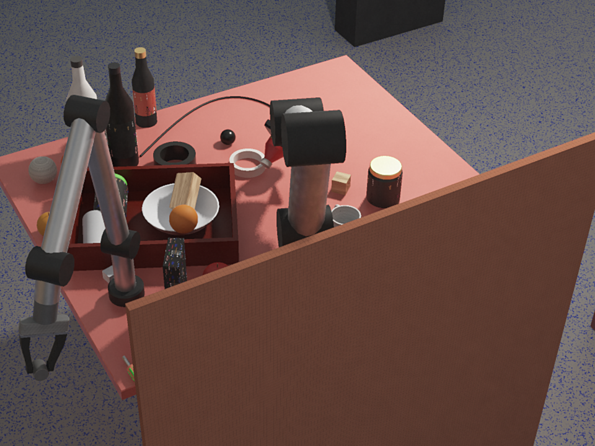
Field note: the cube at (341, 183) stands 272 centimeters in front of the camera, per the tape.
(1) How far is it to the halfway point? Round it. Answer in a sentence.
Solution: That comes to 136 centimeters.
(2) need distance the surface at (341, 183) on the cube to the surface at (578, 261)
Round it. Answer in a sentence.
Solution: The straight-line distance between the surface at (341, 183) on the cube and the surface at (578, 261) is 62 centimeters.
